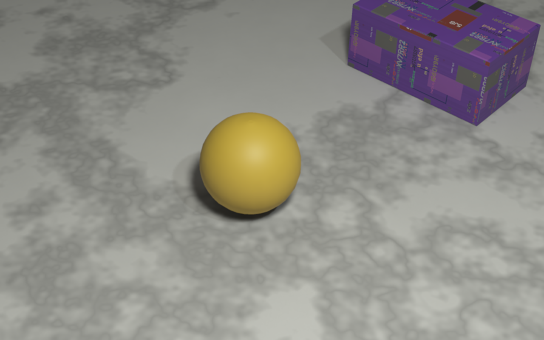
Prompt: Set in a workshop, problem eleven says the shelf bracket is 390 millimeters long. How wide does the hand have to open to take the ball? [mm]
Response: 65 millimeters

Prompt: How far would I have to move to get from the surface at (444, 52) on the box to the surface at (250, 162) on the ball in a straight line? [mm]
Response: 201 millimeters

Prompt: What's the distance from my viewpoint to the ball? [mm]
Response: 546 millimeters

